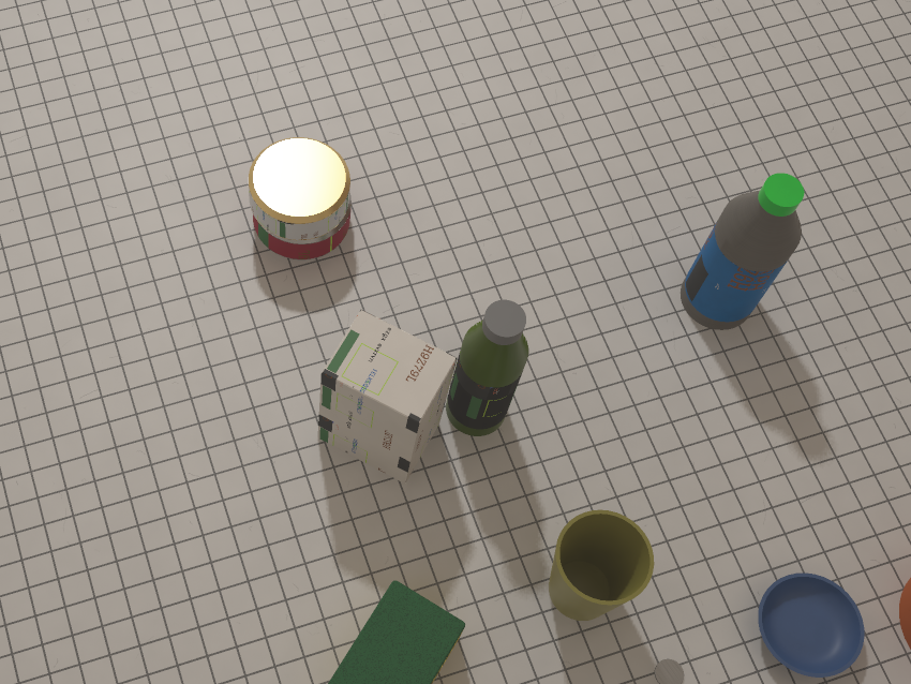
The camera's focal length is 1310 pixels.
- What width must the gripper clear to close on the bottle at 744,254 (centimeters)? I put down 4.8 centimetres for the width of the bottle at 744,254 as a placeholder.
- 6 centimetres
